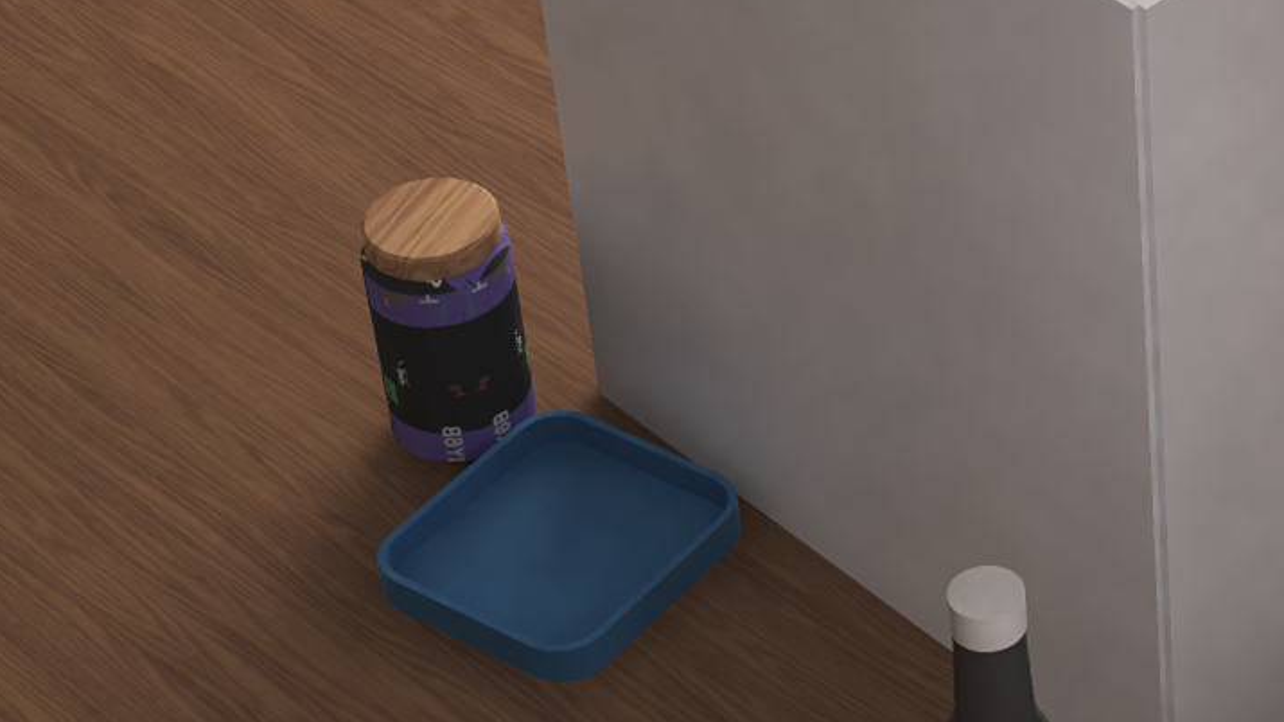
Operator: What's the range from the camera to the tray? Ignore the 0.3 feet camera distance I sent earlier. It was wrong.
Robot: 6.8 feet
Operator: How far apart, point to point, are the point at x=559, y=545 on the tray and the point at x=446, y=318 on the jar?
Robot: 0.4 feet
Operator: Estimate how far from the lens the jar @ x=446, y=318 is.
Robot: 6.8 feet
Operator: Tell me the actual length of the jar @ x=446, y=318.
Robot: 0.5 feet
